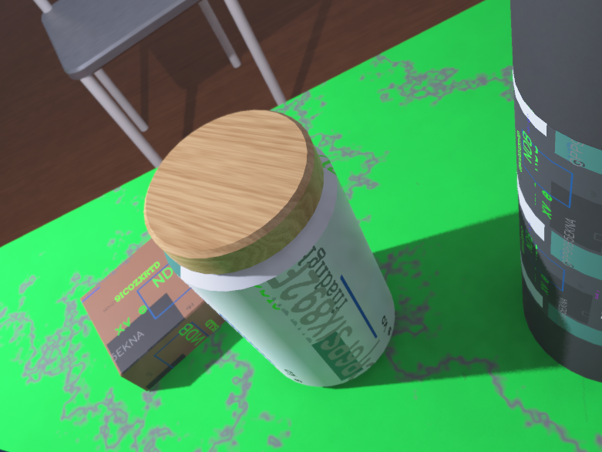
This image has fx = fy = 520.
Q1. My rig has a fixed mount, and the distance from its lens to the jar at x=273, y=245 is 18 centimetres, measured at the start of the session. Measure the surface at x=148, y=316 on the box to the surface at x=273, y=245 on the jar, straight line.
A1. 16 centimetres.

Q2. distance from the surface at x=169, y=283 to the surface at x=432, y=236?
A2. 15.9 centimetres.

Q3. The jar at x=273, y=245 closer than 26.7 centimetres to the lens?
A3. Yep.

